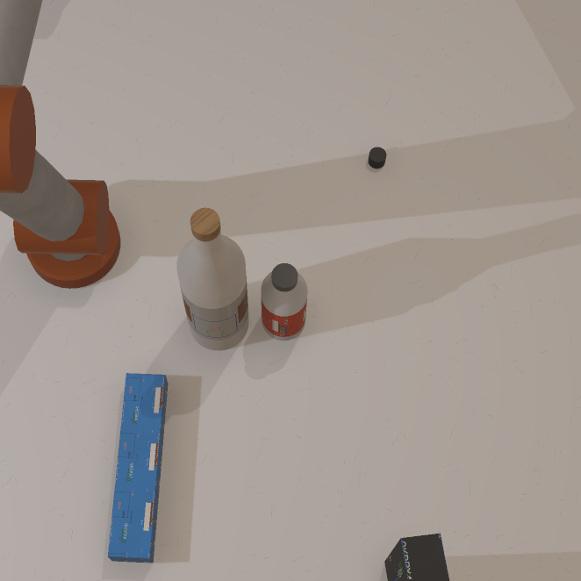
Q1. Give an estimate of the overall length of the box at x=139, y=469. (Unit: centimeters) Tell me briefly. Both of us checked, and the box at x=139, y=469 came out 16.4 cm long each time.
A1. From what you told me, 16.4 cm.

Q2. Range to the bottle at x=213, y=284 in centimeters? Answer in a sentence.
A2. It's 88.6 cm away.

